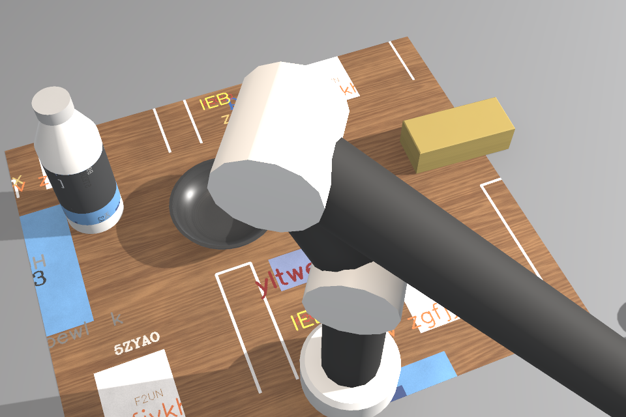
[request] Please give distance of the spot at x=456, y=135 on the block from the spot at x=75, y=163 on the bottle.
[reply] Roughly 13.9 inches
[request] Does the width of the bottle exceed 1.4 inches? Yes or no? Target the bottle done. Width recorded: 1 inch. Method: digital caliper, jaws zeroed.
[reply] No
